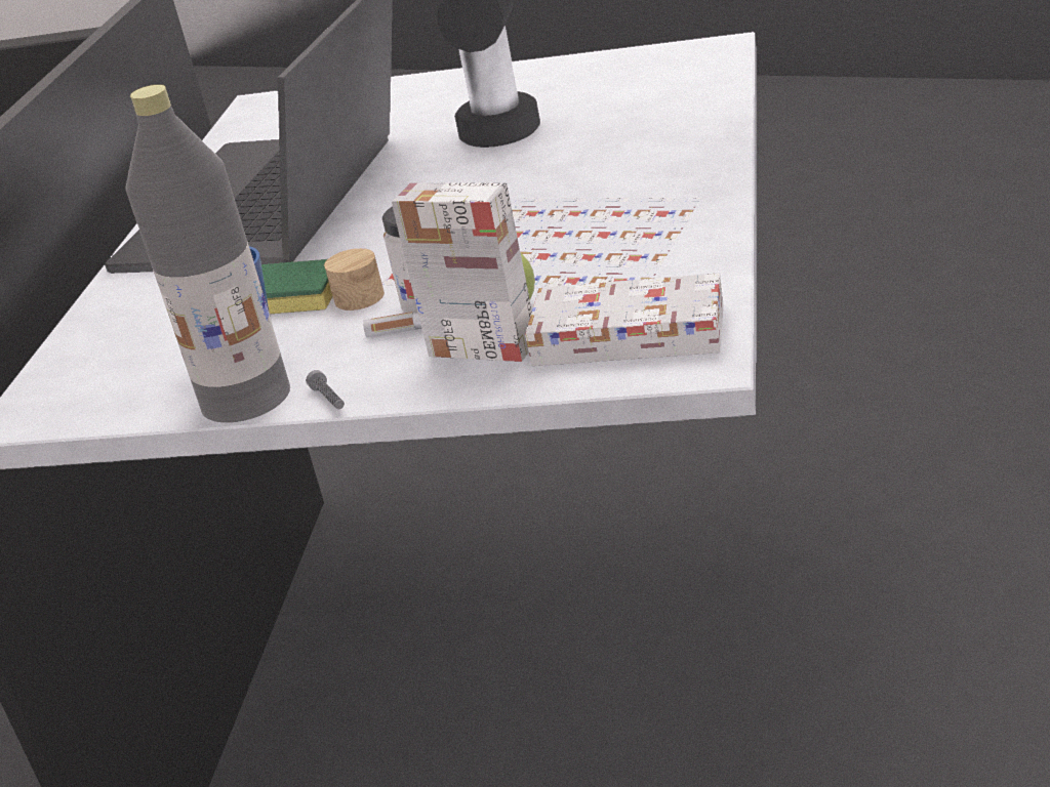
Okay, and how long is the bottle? 1 foot.
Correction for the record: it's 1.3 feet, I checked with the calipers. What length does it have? 1.3 feet end to end.
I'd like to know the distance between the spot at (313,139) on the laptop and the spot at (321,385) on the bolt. Straight line: 1.6 feet.
